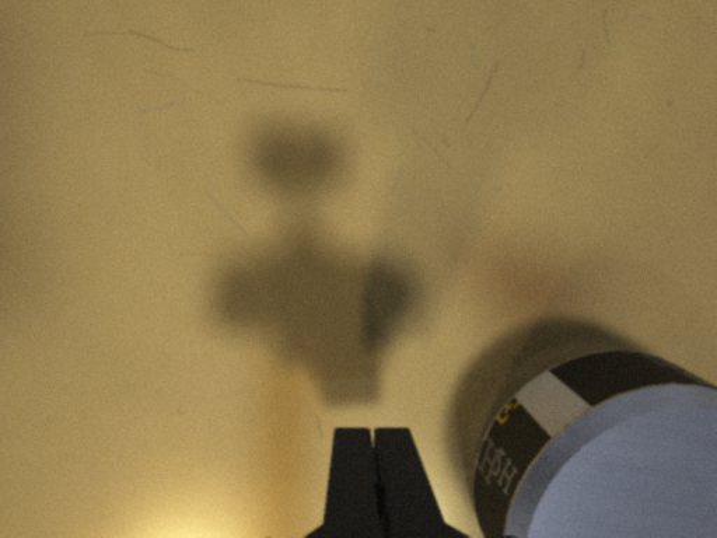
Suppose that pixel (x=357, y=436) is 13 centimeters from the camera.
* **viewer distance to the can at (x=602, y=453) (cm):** 13
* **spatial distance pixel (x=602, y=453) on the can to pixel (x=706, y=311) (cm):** 7
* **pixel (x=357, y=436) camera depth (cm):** 13
